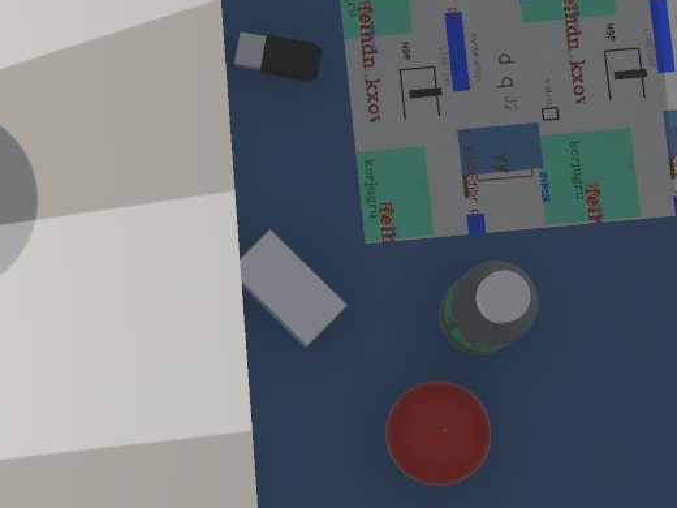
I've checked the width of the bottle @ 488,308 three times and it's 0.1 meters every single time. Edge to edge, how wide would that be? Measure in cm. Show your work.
Physical size ≈ 10.0 cm (from the question)
There's nothing to calculate: the width is 10.0 cm.
